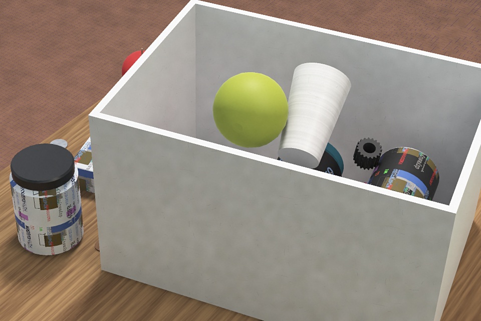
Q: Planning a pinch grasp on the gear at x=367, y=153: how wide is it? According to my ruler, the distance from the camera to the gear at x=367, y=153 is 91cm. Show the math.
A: Depth ~ 91.0 cm (given)
Endpoints: (355, 150), (379, 157)
Size in pixels = sqrt((379 - 355)**2 + (157 - 150)**2) = 25 px
Focal length ~ 1020 px
True size = depth * size in pixels / focal length = 91.0 * 25 / 1020 = 2.2 cm
